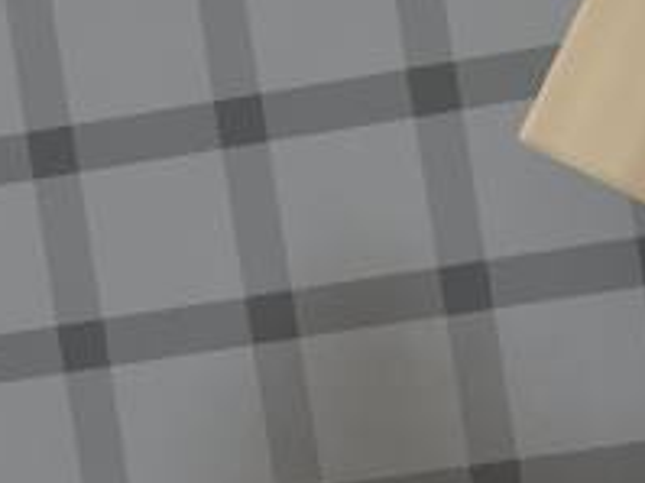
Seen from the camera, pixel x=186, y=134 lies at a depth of 6.7 inches.
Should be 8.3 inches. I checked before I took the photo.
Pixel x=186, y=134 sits 8.3 inches from the camera.
